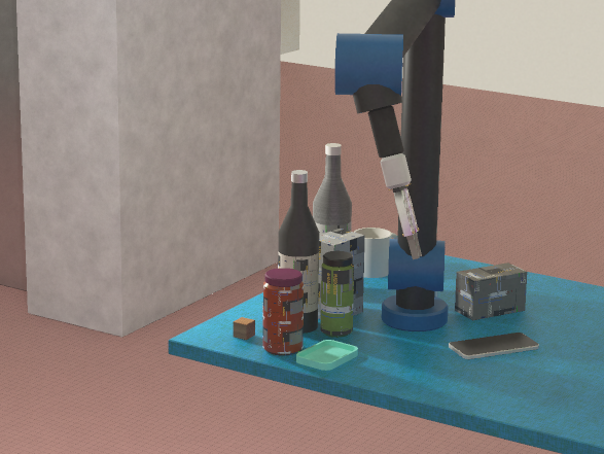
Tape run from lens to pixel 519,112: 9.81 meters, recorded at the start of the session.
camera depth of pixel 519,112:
9.81 meters
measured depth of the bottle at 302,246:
4.15 meters
